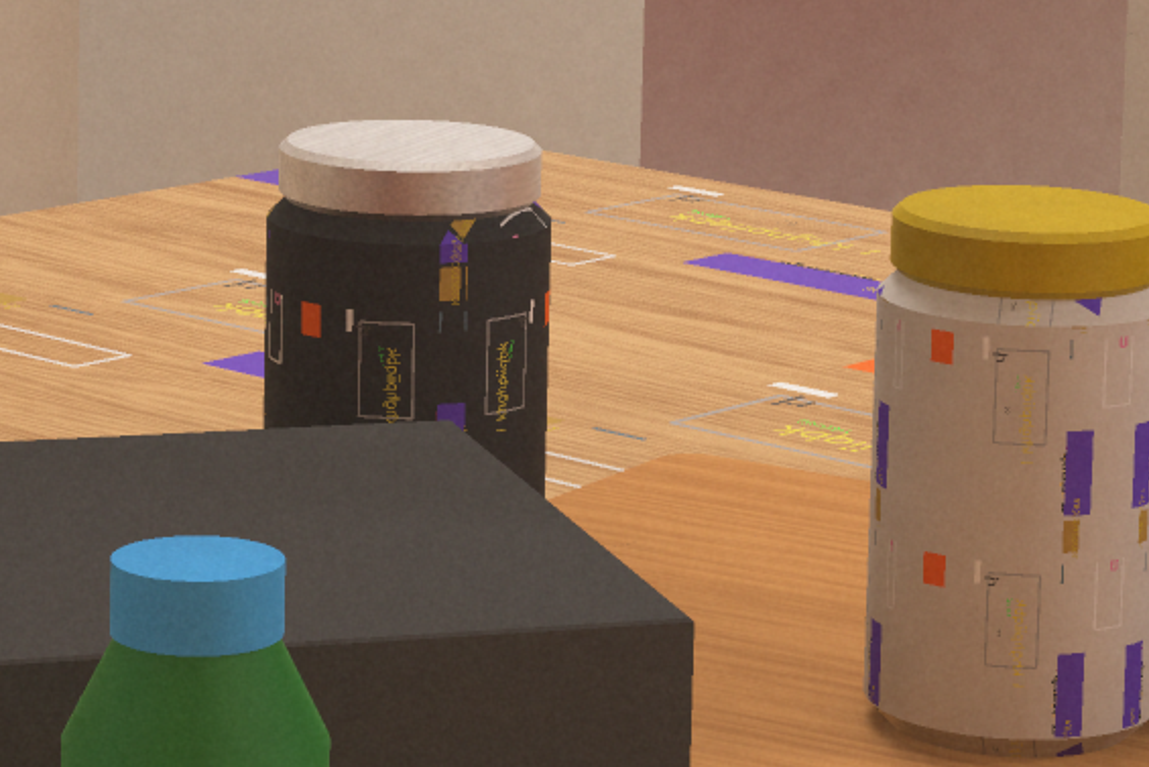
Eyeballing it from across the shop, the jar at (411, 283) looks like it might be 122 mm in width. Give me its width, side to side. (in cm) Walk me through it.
Distance: about 117.1 cm
Opposite edges: (265, 303), (547, 310)
Size in the image = sqrt((547 - 265)^2 + (310 - 303)^2) = 282 px
Focal length: about 4600 px
Physical size = distance * size in the image / focal length = 117.1 * 282 / 4600 = 7.2 cm
